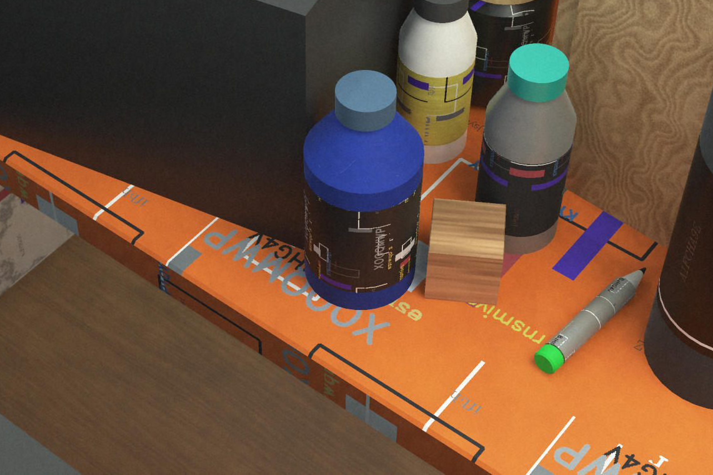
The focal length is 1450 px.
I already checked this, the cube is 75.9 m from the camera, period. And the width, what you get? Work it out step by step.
75.9 m can't be right, so I'll go by the picture.
Depth ~ 75.9 cm
Edge pixels: (428, 248), (503, 255)
Apparent size = sqrt((503 - 428)**2 + (255 - 248)**2) = 75 px
Actual size = depth * apparent size / focal length = 75.9 * 75 / 1450 = 3.9 cm
